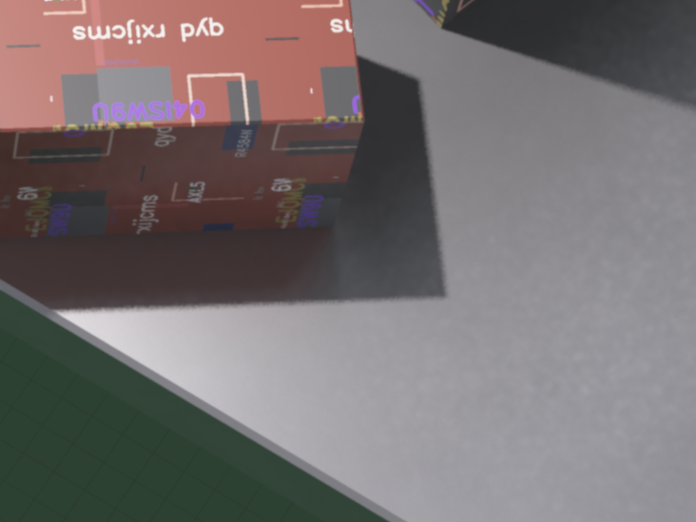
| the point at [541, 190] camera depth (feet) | 5 |
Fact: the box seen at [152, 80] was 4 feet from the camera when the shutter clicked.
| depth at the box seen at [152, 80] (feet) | 4 |
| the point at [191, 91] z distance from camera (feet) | 4 |
